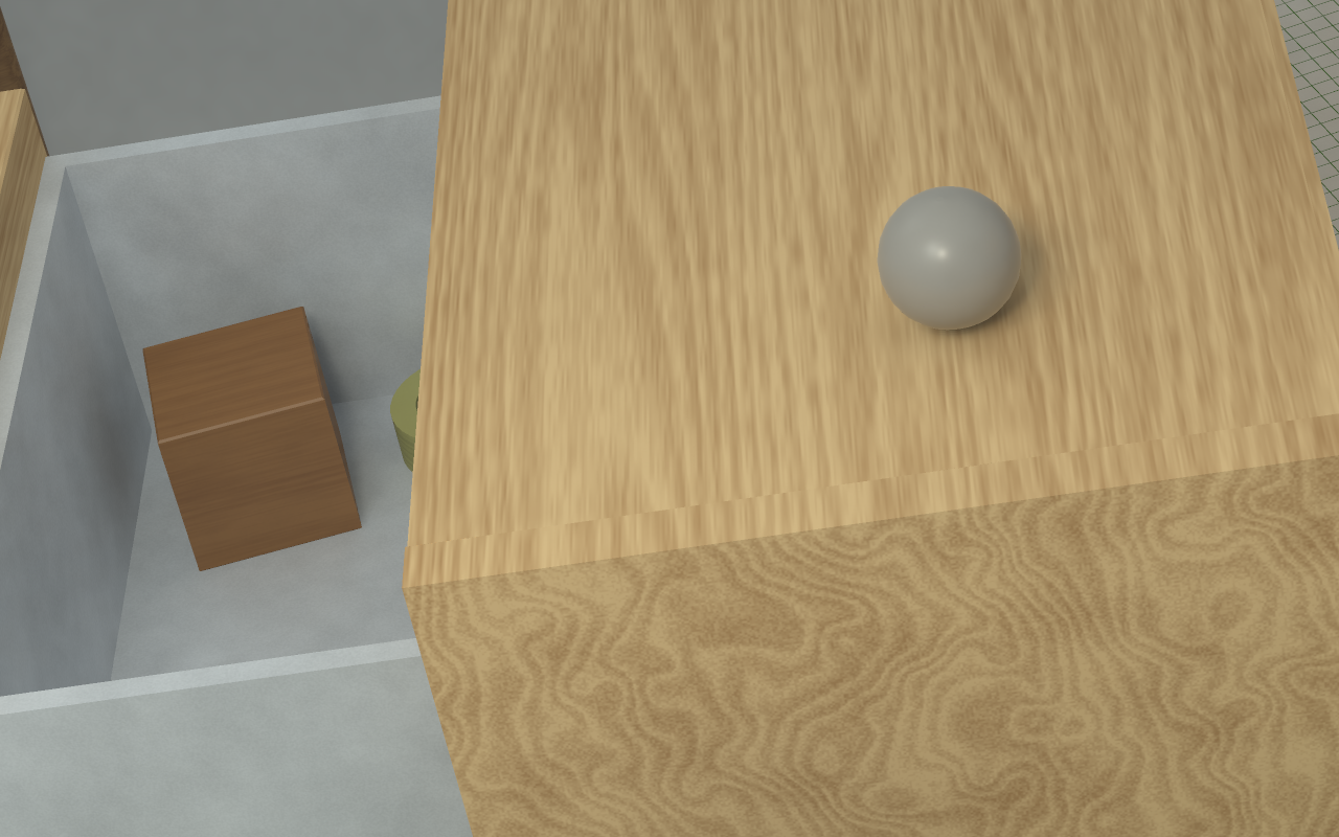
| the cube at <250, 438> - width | 0.06m |
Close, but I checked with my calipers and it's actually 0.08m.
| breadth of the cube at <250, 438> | 0.08m |
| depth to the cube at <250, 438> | 1.73m |
